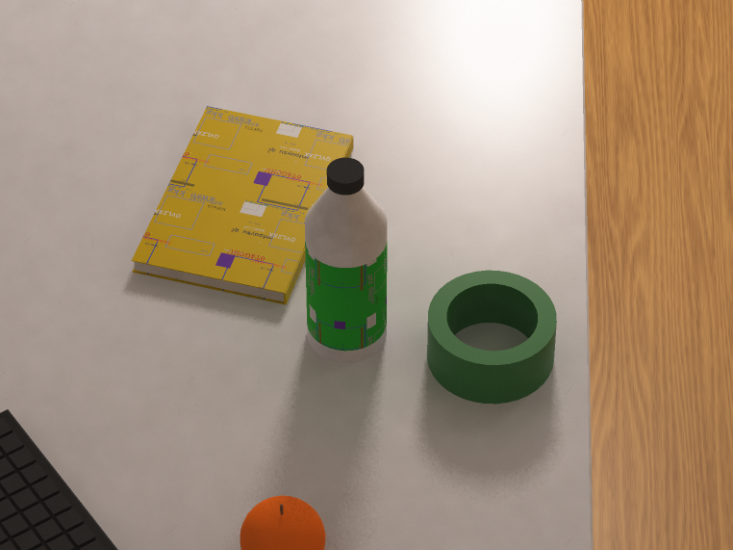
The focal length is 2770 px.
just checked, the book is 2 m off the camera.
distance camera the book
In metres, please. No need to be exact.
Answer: The depth is 2 m.
